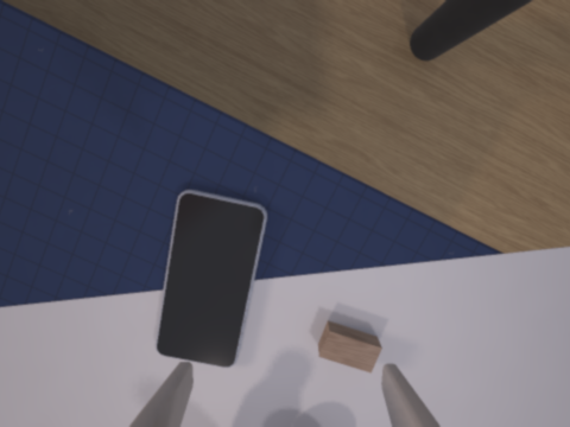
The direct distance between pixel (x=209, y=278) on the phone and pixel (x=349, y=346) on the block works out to 129 mm.
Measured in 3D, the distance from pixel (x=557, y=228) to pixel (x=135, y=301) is 1123 mm.
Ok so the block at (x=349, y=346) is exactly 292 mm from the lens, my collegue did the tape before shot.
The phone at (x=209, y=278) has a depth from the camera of 294 mm.
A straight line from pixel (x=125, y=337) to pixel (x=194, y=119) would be 198 mm long.
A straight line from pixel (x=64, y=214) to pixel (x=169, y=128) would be 112 mm long.
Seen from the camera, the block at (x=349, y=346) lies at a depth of 292 mm.
